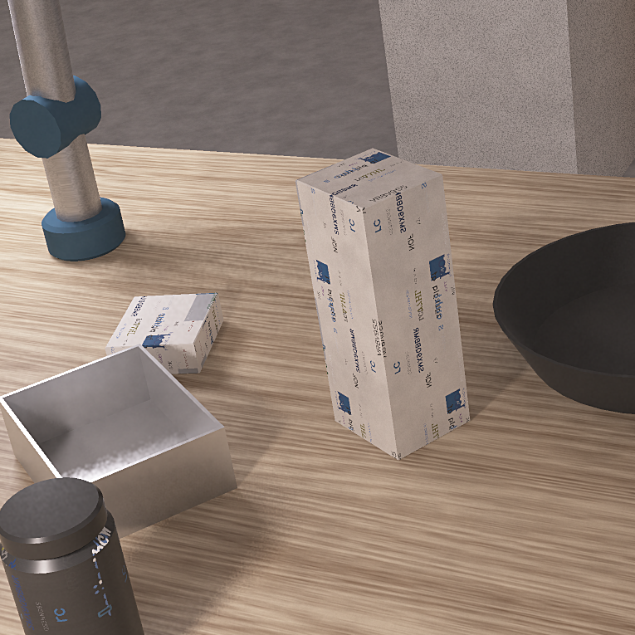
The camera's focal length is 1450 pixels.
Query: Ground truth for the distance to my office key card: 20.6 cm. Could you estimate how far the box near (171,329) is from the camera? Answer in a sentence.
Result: In camera coordinates, the box near (171,329) has a depth of 115.2 cm.
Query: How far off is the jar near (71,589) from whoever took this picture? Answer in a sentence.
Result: The distance from the camera to the jar near (71,589) is 78.4 cm.
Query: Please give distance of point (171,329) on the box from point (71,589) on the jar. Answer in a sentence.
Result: The distance from point (171,329) on the box to point (71,589) on the jar is 39.3 cm.
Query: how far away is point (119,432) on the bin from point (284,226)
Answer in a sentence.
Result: Taking depth into account, point (119,432) on the bin and point (284,226) are 35 cm apart.
